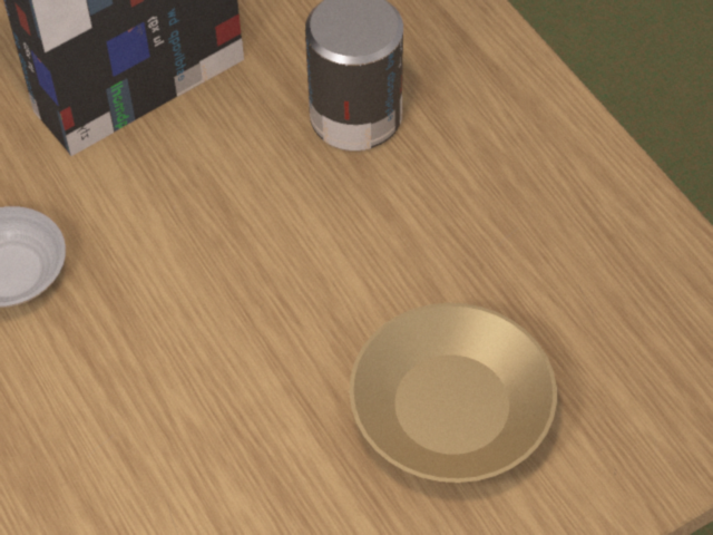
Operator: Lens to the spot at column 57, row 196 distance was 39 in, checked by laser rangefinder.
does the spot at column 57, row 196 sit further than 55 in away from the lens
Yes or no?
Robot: no
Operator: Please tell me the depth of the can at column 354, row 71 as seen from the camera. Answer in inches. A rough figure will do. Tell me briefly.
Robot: The distance between the lens and the can at column 354, row 71 is 37 in.
